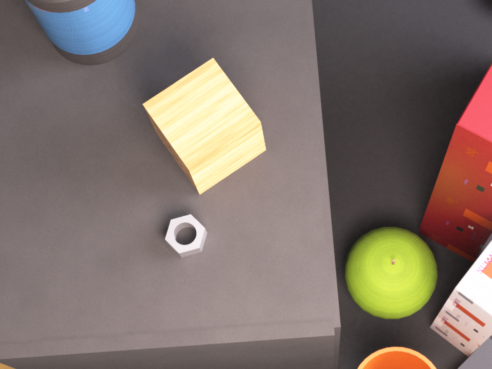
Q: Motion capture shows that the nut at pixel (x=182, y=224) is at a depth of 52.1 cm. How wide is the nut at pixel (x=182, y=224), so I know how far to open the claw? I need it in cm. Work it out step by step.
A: Distance from the camera = 52.1 cm (given)
Endpoints: (170, 220), (201, 251)
Size in pixels = sqrt((201 - 170)**2 + (251 - 220)**2) = 44 px
Focal length ~ 990 px
Real size = distance from the camera * size in pixels / focal length = 52.1 * 44 / 990 = 2.3 cm
